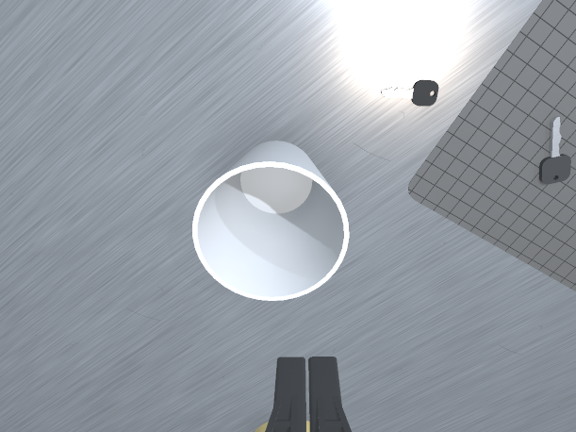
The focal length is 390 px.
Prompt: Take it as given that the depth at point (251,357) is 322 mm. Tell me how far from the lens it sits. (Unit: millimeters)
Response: 322 mm

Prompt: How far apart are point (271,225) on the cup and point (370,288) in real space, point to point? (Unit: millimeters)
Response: approx. 96 mm

